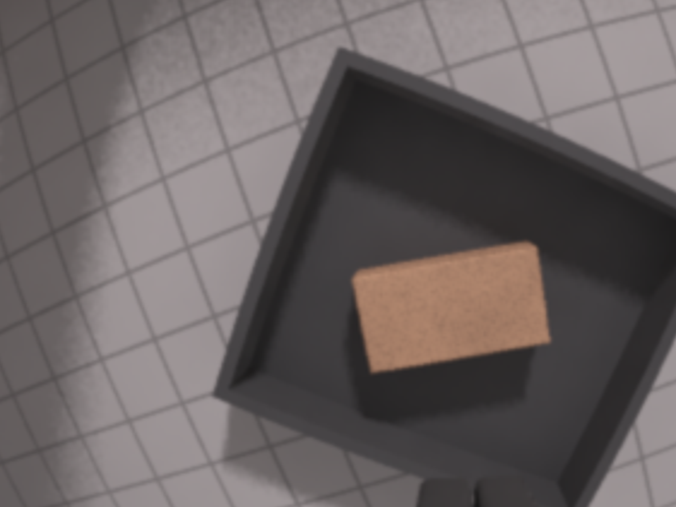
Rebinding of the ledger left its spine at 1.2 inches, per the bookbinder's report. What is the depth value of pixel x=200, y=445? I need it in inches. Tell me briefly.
Seen from the camera, pixel x=200, y=445 lies at a depth of 12.7 inches.
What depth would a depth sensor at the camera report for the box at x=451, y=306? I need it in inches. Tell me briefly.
The box at x=451, y=306 is at a depth of 10.4 inches.
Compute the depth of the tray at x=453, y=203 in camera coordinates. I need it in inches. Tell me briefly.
In camera coordinates, the tray at x=453, y=203 has a depth of 11.3 inches.
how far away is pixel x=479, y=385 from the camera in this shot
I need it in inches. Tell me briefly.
Pixel x=479, y=385 has a depth from the camera of 11.6 inches.
